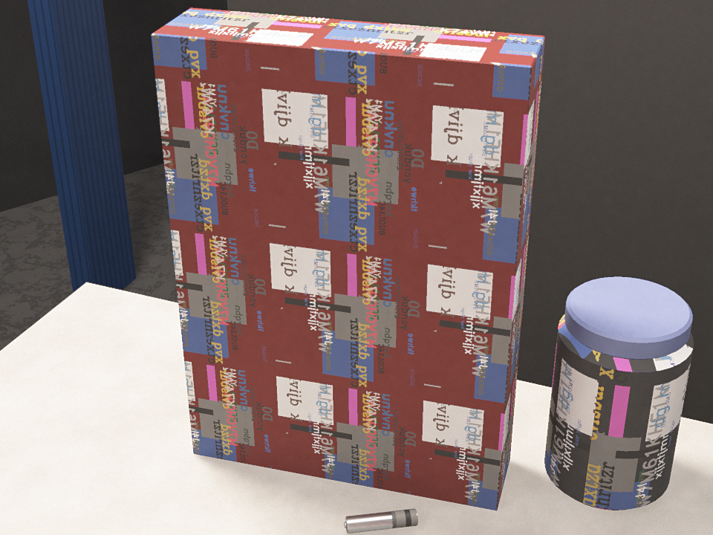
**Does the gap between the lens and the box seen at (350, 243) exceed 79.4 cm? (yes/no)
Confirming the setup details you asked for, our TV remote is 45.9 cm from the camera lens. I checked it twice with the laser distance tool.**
No

